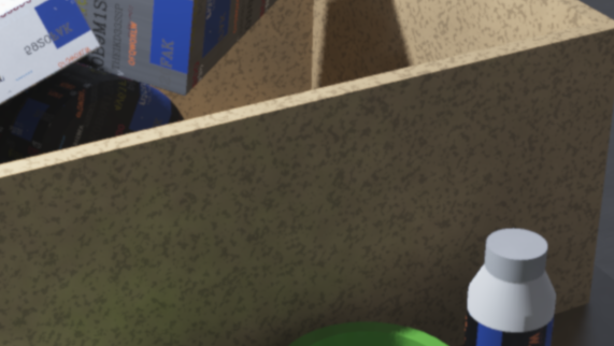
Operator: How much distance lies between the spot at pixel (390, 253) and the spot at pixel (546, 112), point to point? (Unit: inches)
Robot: 4.3 inches.
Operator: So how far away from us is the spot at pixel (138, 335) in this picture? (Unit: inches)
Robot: 32.8 inches.
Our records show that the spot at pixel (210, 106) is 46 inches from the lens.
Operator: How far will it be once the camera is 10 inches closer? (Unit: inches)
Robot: 36 inches.
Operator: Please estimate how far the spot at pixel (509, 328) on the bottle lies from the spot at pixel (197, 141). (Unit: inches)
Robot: 7.4 inches.
